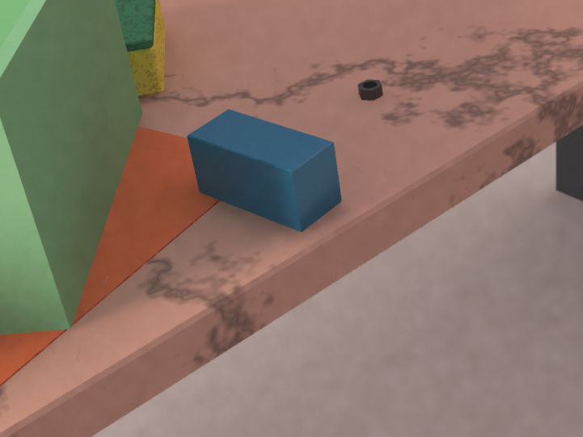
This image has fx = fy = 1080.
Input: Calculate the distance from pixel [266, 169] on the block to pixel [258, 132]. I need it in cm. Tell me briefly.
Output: Somewhere around 3 cm.
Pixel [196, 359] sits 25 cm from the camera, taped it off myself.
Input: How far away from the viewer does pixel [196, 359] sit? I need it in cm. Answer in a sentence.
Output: The camera is 25 cm from pixel [196, 359].
